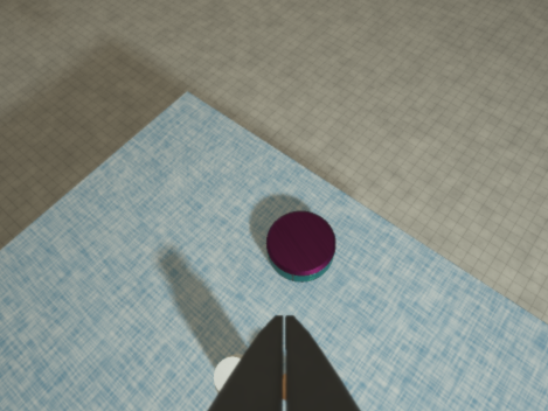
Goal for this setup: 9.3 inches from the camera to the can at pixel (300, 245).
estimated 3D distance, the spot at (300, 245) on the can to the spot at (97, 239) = 10.8 inches
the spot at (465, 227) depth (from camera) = 48.1 inches
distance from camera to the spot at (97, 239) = 20.3 inches
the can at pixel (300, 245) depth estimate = 18.1 inches
